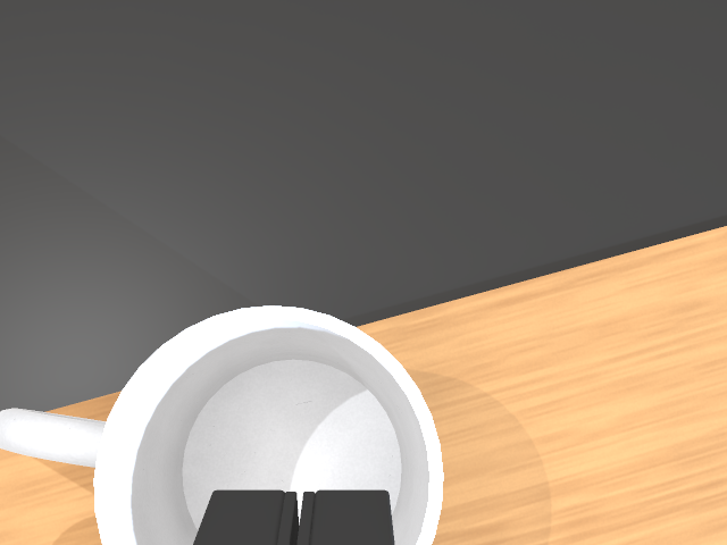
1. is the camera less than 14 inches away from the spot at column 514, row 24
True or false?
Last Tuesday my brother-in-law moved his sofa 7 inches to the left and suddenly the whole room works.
True.
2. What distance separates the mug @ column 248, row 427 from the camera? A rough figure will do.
Roughly 11 inches.
